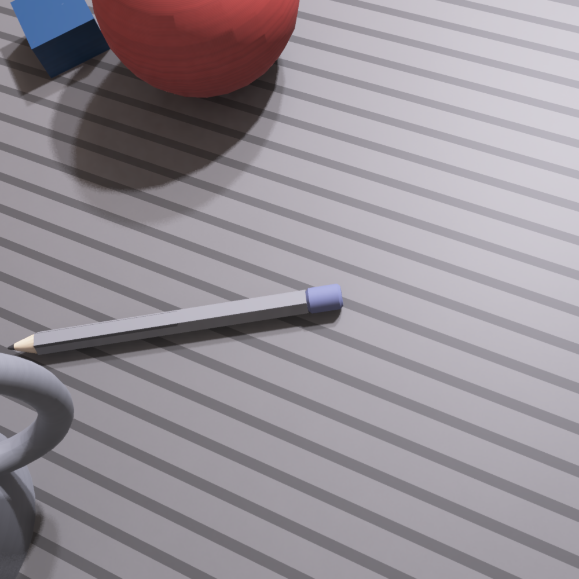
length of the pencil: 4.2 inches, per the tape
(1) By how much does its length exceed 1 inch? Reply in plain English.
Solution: Going by the figure you gave, it's 3.2 inches.
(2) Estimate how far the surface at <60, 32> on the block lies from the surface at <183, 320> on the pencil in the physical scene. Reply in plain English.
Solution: 4.8 inches
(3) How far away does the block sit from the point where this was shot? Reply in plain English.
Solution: The camera is 10.7 inches from the block.
